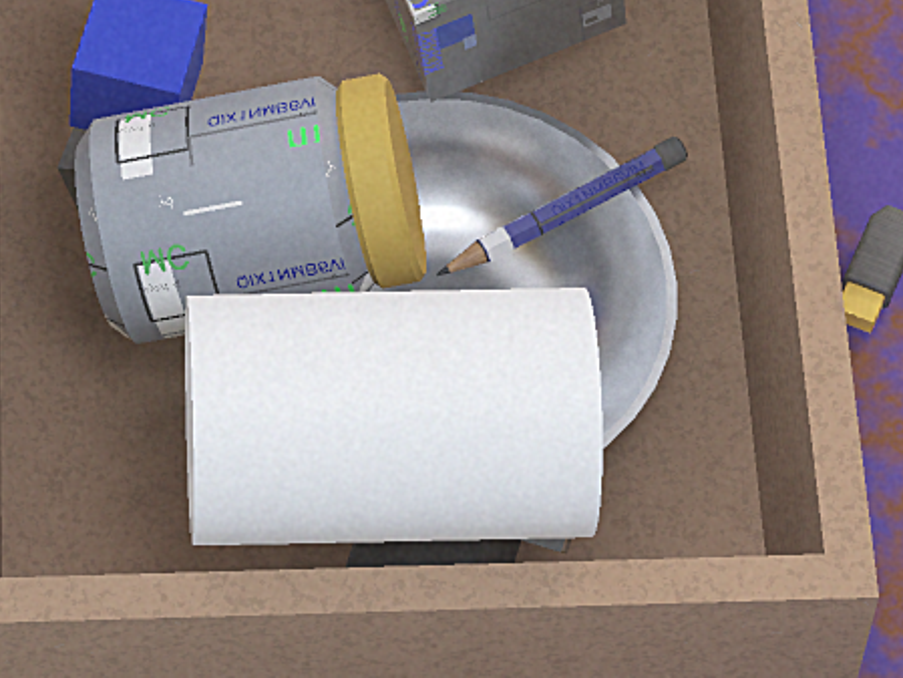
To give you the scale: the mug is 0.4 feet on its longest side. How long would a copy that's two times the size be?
0.8 feet

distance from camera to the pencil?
about 5.1 feet

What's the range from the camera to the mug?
about 4.5 feet

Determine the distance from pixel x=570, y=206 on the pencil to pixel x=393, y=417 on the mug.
about 0.7 feet

